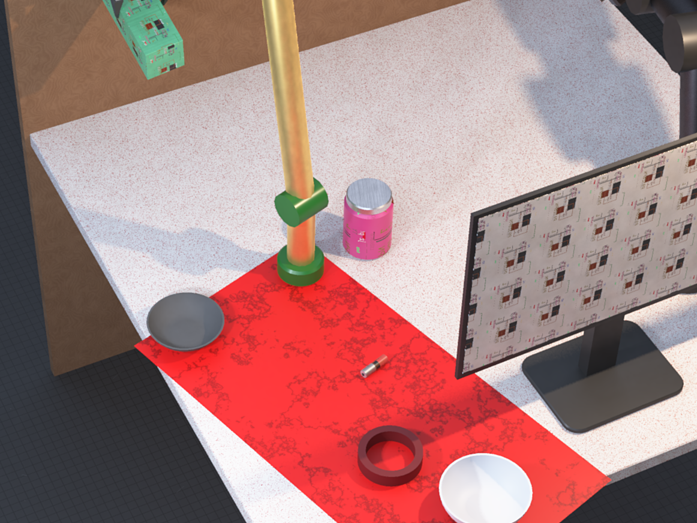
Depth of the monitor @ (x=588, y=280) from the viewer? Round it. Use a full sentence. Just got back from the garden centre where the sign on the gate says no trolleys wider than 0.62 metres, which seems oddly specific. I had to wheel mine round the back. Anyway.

The distance from the camera to the monitor @ (x=588, y=280) is 2.9 metres.

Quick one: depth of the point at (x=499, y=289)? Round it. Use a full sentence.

The distance between the lens and the point at (x=499, y=289) is 2.8 metres.

